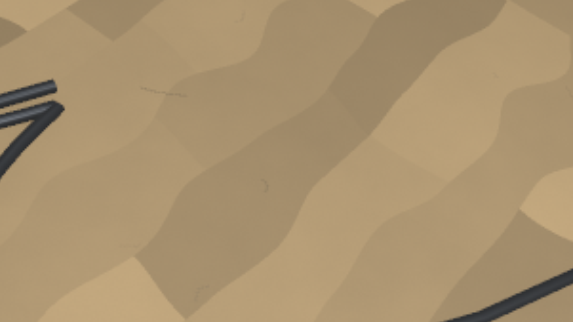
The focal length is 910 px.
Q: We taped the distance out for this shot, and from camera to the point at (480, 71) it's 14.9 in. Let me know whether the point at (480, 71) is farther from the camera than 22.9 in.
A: No.
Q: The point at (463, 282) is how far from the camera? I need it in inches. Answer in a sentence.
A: It's 12.2 in away.
